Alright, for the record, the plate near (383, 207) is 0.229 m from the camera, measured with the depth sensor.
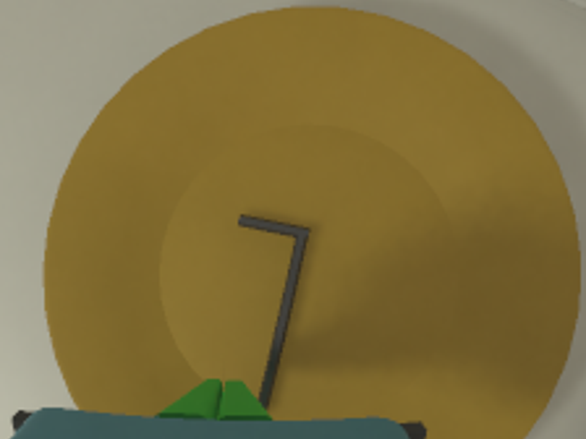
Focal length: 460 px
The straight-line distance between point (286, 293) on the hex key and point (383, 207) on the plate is 0.065 m.
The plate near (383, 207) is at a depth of 0.229 m.
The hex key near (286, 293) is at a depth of 0.222 m.
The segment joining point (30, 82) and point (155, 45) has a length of 0.096 m.
